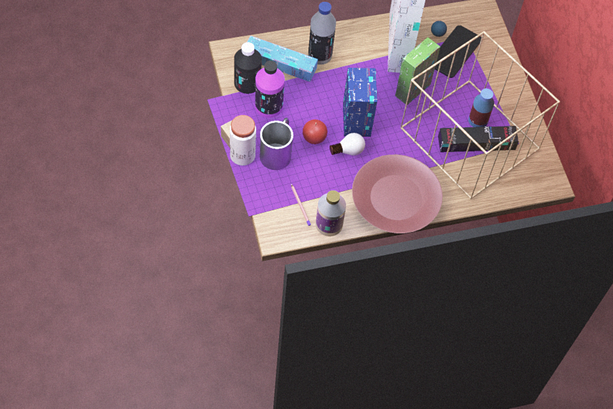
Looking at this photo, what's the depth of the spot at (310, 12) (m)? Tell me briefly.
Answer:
Roughly 4.03 metres from the viewpoint.
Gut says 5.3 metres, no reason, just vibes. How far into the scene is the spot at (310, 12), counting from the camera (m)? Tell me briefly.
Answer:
The camera is 4.03 metres from the spot at (310, 12).
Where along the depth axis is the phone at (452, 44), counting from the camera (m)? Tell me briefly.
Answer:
I'd estimate 2.95 metres.
